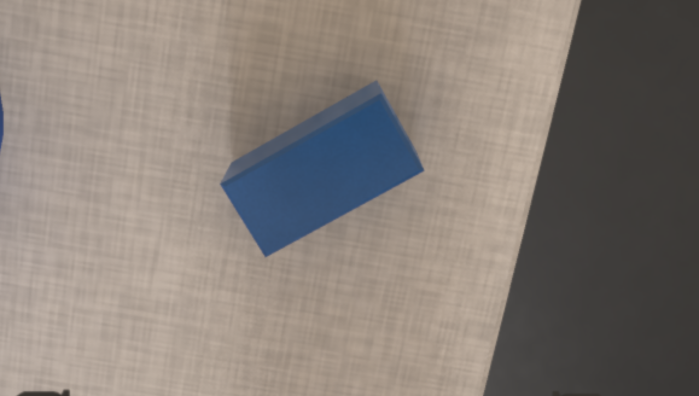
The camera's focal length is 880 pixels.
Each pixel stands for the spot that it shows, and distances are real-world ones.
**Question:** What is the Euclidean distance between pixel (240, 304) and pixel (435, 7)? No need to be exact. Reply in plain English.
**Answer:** Around 0.1 meters, point to point.

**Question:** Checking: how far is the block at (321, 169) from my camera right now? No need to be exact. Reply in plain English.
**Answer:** Around 0.22 meters.

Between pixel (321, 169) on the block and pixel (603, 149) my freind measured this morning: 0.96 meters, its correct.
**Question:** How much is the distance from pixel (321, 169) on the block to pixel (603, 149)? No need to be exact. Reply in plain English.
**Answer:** 0.96 meters

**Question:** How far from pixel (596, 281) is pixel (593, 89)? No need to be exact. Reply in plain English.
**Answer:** 0.25 meters

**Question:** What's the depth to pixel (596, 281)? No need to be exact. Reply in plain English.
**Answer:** It's 1.16 meters away.

